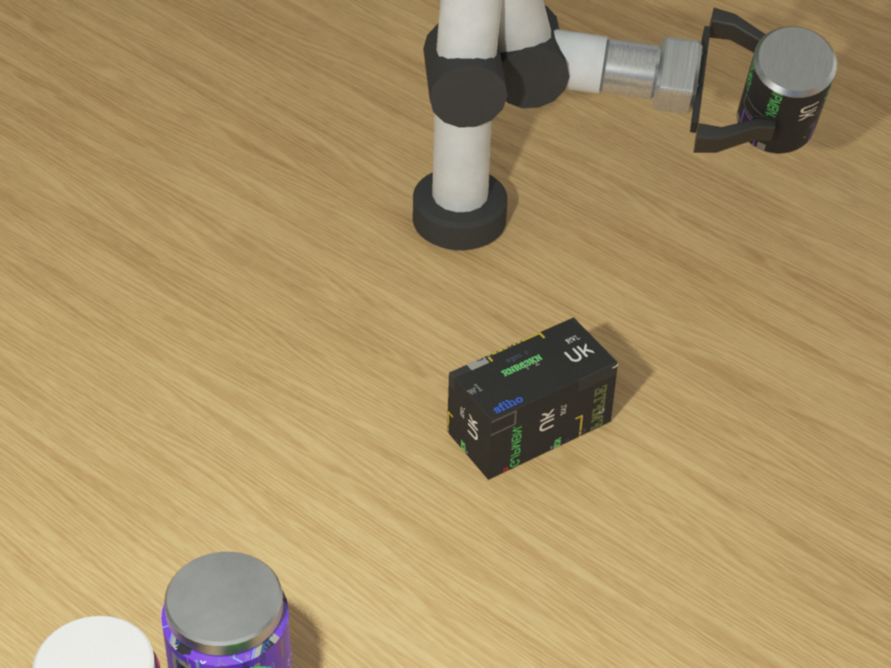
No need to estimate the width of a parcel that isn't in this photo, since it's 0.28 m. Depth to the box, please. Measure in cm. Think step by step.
True size: about 9.6 cm
Edge pixels: (508, 345), (556, 447)
Size in the image = sqrt((556 - 508)^2 + (447 - 345)^2) = 113 px
Focal length: about 1850 px
Distance = focal length * true size / size in the image = 1850 * 9.6 / 113 = 157.2 cm
